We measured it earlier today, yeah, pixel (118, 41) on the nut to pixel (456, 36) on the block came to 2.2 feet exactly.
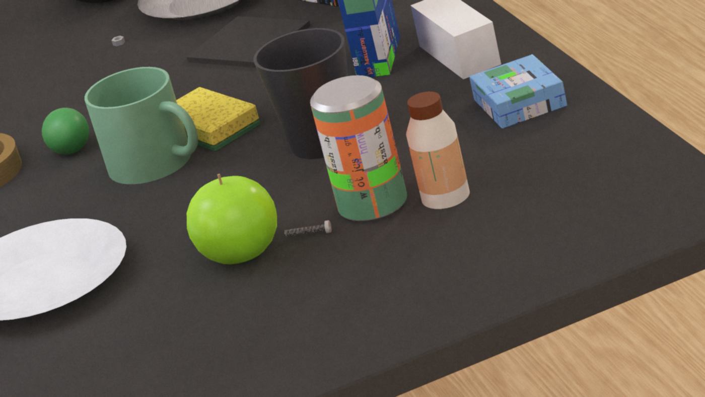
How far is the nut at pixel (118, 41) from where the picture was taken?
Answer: That's 10.4 feet.
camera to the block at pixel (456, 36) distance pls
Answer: It's 9 feet away.
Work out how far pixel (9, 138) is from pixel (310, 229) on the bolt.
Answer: Straight line: 2 feet.
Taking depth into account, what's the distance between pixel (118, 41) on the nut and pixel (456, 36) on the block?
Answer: 2.2 feet
